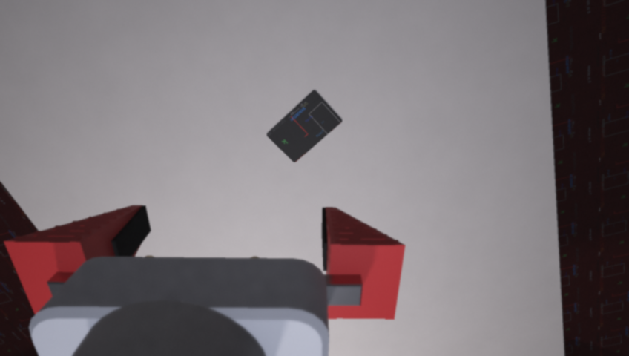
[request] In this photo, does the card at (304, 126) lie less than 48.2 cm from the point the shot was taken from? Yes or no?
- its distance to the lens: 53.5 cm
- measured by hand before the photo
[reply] no
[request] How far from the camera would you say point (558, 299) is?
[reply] around 66.9 cm
